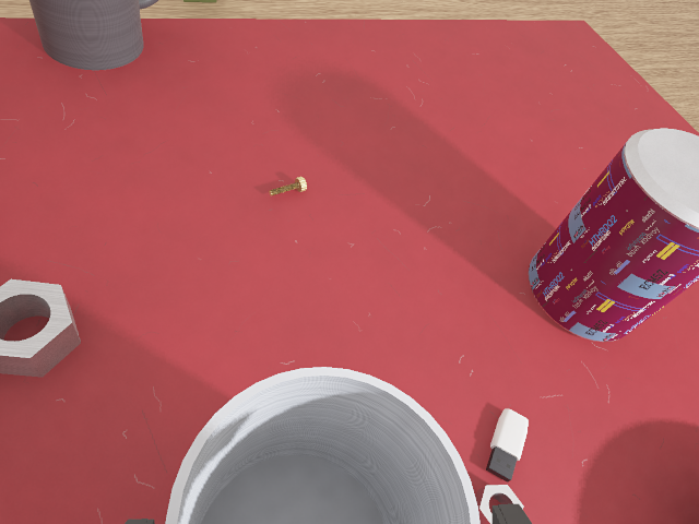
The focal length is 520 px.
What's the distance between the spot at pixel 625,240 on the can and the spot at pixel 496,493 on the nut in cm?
about 13.9 cm
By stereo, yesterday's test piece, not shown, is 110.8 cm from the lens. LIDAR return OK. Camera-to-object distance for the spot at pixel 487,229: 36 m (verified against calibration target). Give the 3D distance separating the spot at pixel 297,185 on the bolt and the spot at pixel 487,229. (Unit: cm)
about 13.4 cm
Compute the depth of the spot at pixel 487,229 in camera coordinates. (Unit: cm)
It looks closer to 35.8 cm, so I'd double-check that 36 m.
